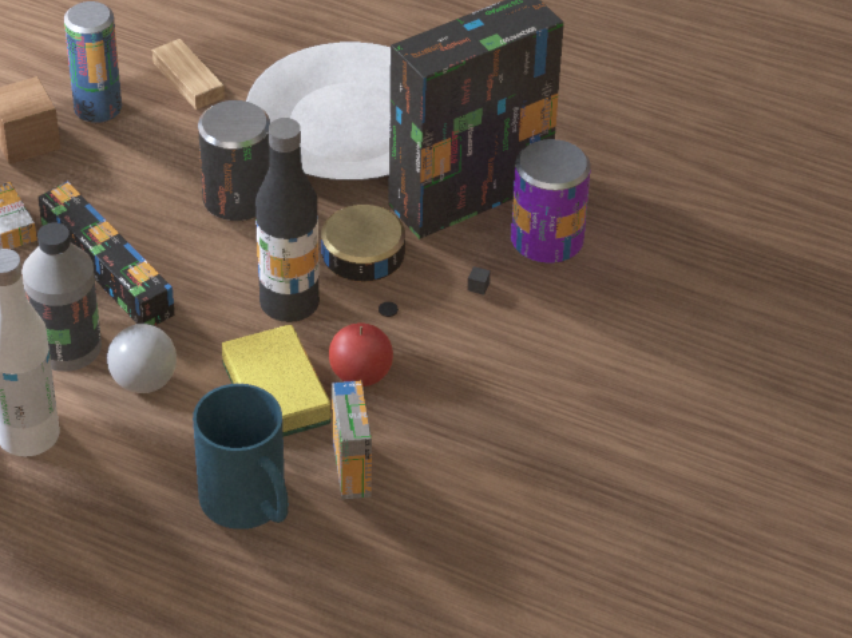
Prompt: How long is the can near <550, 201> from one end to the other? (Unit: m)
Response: 0.13 metres.

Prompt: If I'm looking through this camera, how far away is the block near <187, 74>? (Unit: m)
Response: 2.58 metres.

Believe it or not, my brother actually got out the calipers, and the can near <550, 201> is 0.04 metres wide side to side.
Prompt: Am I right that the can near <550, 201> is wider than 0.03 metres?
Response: Yes.

